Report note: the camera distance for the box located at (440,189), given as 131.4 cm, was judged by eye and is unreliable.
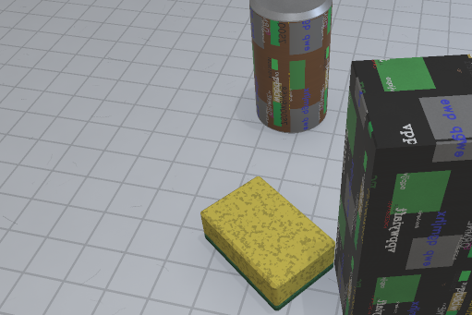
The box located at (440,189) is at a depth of 25.5 cm.
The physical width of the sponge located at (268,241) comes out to 6.1 cm.
